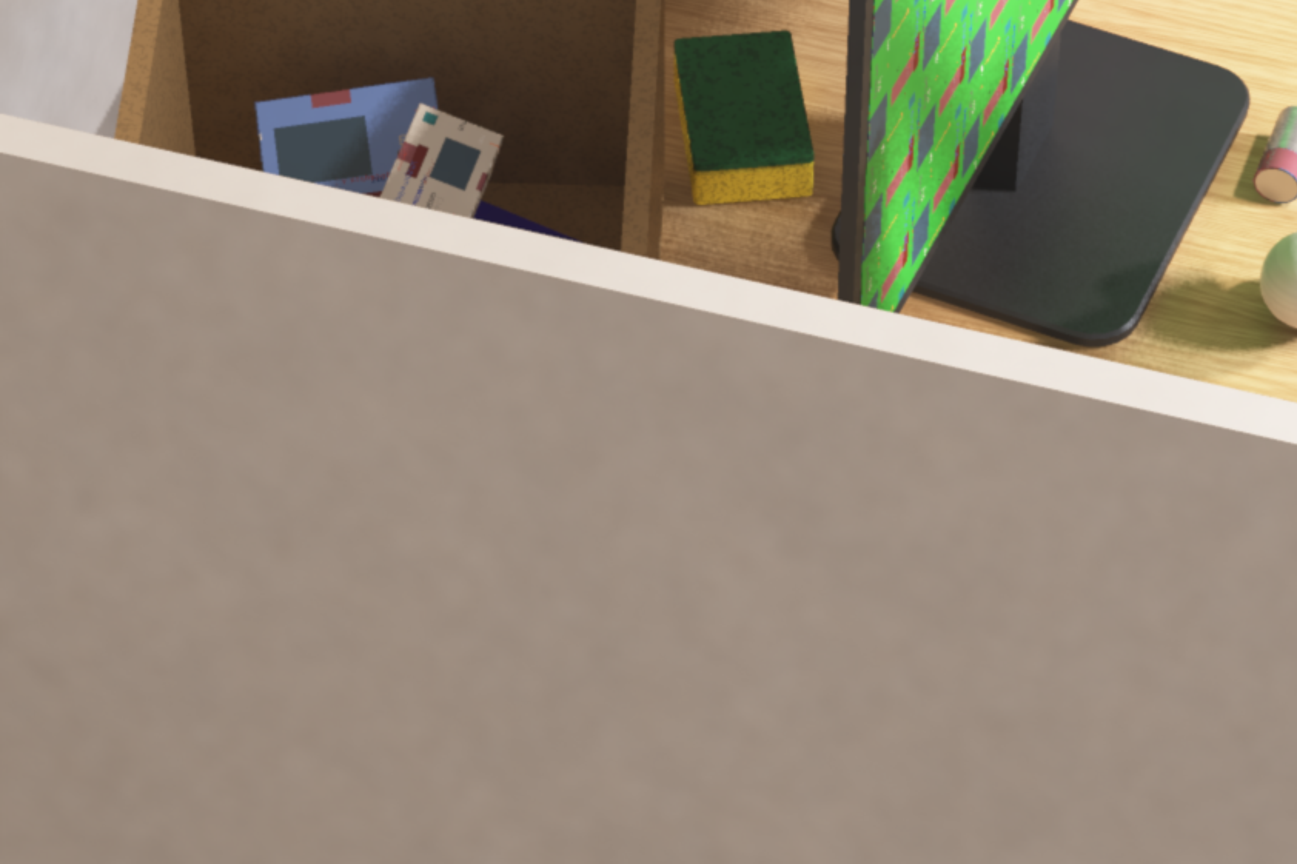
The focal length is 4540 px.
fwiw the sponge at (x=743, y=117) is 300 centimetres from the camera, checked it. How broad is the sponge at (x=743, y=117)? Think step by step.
Distance from the camera: about 300.0 cm (as stated)
Endpoints: (681, 122), (805, 112)
Apparent size = sqrt((805 - 681)^2 + (122 - 112)^2) = 124 px
True size = distance from the camera * apparent size / focal length = 300.0 * 124 / 4540 = 8.2 cm
